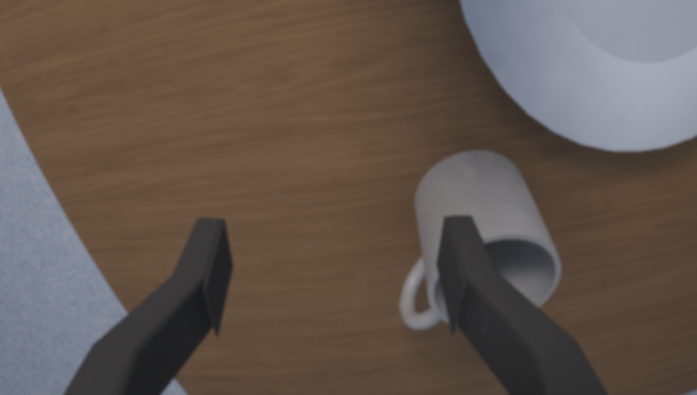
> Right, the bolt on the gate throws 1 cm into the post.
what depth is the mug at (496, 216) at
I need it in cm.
24
